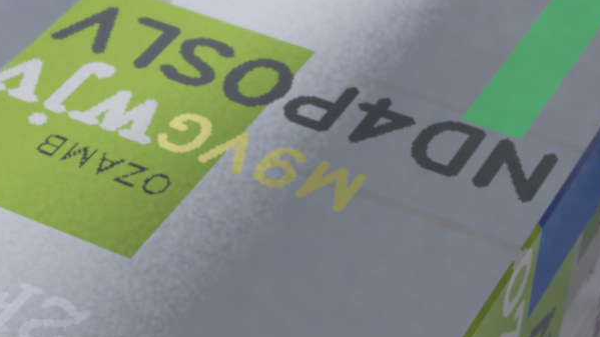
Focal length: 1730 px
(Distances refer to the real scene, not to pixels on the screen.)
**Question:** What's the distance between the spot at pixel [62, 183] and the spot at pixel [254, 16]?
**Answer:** 51 millimetres

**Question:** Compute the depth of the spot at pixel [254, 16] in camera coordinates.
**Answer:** 285 millimetres

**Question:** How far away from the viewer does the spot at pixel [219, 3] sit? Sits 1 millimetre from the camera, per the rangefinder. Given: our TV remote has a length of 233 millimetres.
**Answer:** That 1 millimetre doesn't fit this picture. I'd estimate 287 millimetres.

